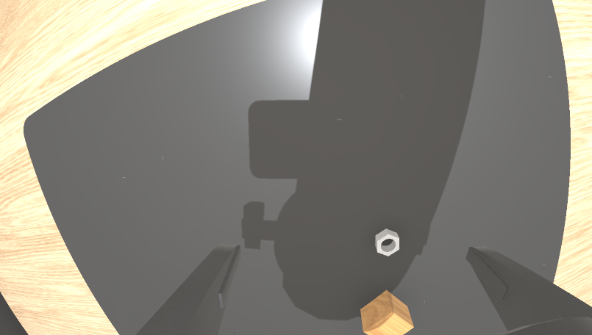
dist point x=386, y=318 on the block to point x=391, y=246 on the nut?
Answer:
About 5.5 centimetres
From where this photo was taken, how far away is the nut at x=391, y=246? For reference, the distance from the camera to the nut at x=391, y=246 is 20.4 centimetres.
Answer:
20.4 centimetres
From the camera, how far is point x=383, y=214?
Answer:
About 20.2 centimetres
